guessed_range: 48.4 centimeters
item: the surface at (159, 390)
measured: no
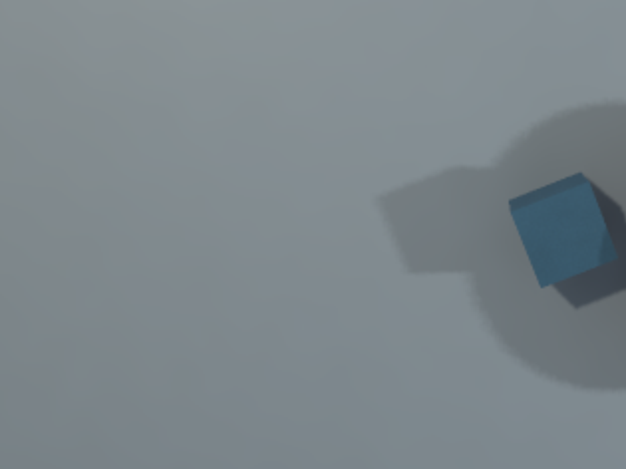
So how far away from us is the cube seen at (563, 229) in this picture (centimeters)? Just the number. 27.2
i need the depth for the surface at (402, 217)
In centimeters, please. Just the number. 30.9
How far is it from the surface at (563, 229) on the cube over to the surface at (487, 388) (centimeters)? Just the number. 7.4
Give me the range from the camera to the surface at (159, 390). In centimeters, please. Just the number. 33.8
